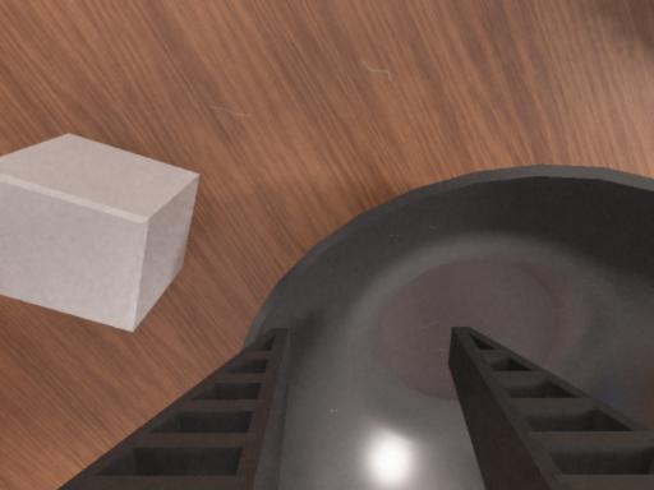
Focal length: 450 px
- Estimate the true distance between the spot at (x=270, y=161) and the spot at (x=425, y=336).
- Roughly 10 cm.
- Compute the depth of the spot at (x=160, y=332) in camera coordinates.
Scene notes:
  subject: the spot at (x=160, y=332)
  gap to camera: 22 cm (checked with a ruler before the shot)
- 22 cm.
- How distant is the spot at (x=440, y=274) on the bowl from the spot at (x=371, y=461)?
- Roughly 9.7 cm.
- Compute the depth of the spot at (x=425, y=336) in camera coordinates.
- Roughly 20.6 cm.
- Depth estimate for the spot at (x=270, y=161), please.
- Roughly 17.9 cm.
